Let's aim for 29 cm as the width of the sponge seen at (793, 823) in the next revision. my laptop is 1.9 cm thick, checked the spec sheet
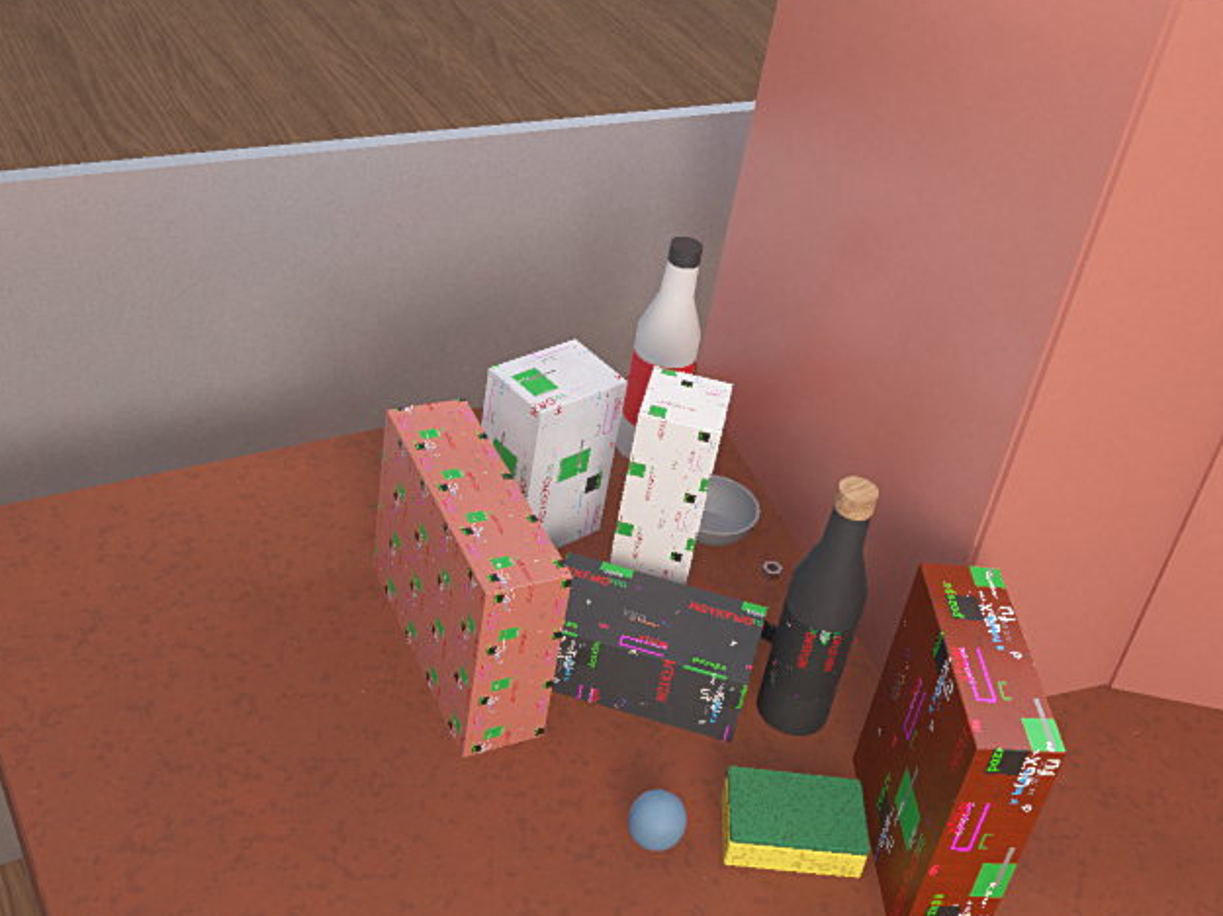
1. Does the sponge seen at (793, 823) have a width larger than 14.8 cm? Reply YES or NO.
NO
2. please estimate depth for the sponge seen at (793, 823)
About 109.8 cm
